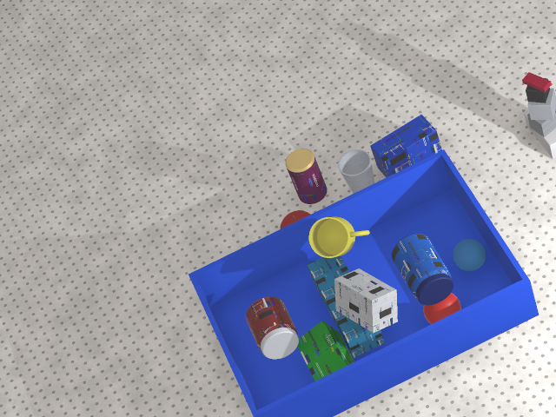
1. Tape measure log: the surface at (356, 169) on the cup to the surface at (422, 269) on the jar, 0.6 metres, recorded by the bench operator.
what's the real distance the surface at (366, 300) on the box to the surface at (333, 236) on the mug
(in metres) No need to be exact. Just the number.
0.3
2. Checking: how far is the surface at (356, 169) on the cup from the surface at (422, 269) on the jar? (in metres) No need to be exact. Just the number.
0.6
